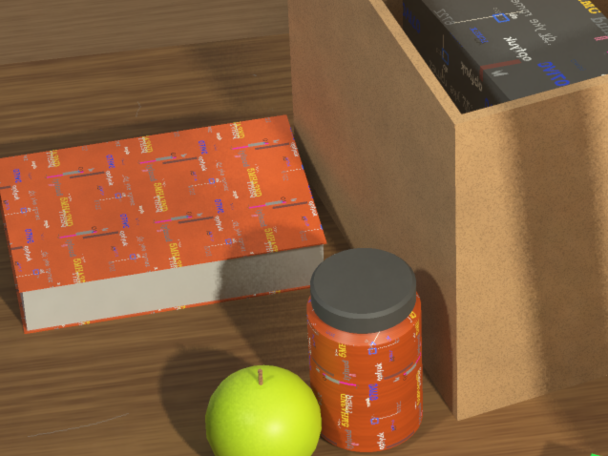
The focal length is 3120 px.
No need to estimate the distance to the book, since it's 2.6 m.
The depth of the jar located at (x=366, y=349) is 2.37 m.
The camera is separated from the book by 2.6 m.
